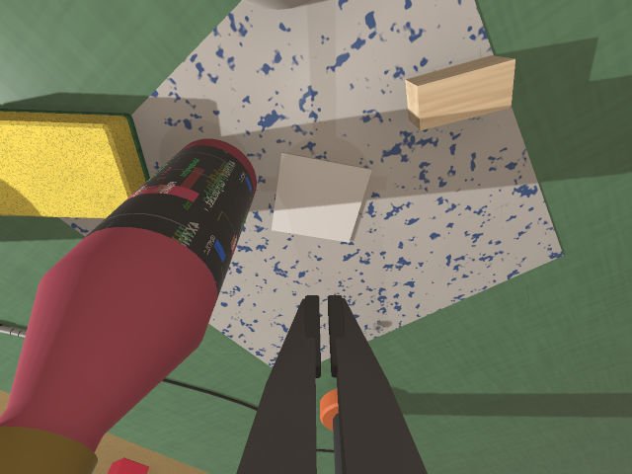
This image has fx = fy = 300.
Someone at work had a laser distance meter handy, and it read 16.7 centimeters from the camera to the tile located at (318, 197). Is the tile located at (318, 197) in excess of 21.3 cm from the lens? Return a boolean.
False

